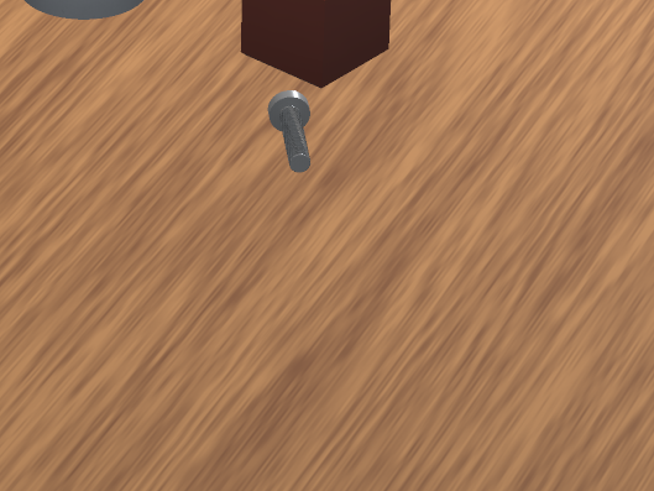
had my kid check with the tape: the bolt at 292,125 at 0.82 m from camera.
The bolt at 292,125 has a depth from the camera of 0.82 m.
